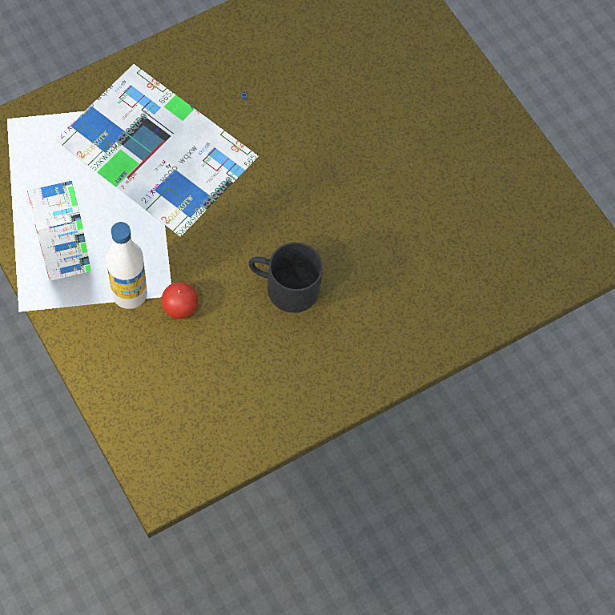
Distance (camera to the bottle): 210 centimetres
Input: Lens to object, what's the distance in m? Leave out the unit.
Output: 2.1
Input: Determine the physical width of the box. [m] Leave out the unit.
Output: 0.07
